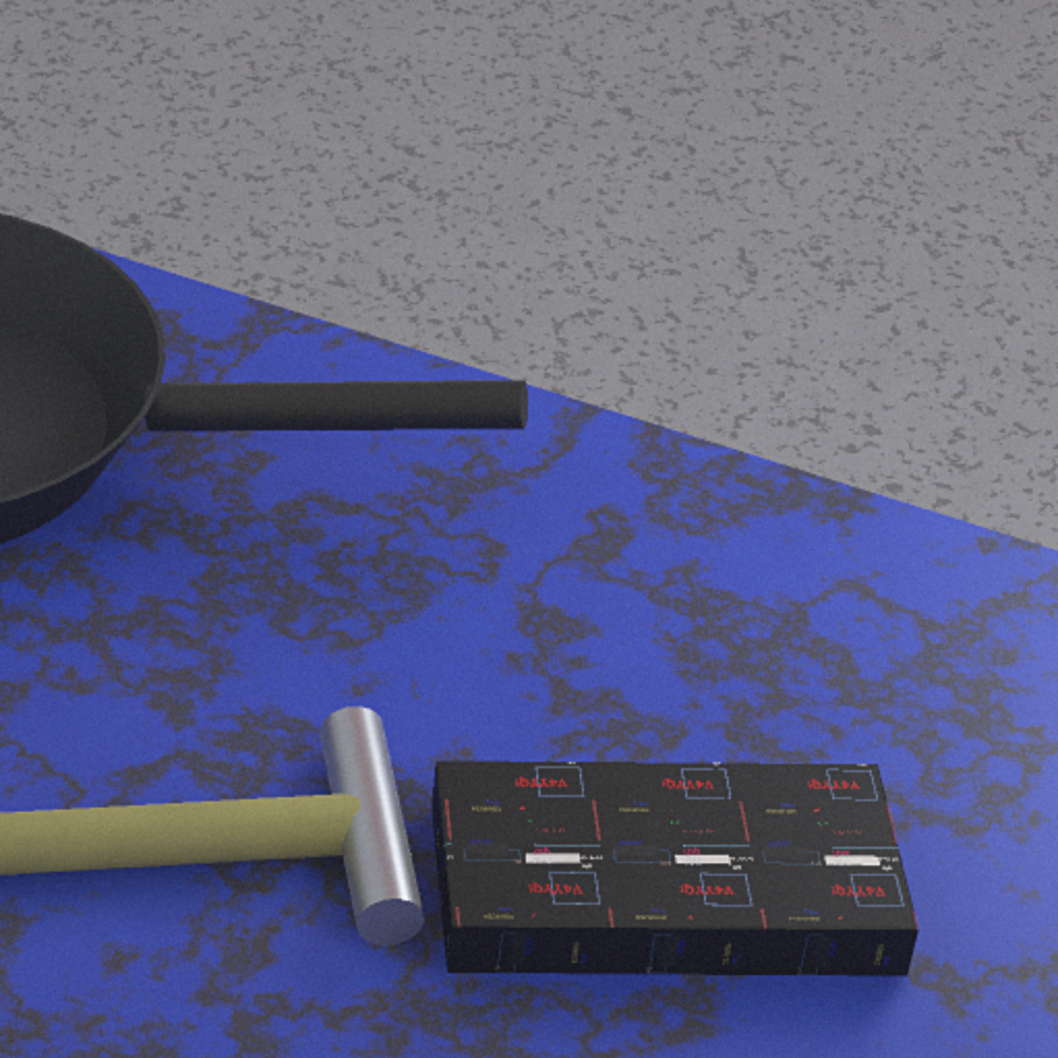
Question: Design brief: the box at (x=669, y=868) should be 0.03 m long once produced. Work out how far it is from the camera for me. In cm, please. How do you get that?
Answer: Real size ~ 18.3 cm
Edge pixels: (437, 866), (903, 870)
Apparent size = sqrt((903 - 437)**2 + (870 - 866)**2) = 466 px
Focal length ~ 3210 px
Depth = focal length * real size / apparent size = 3210 * 18.3 / 466 = 126.1 cm
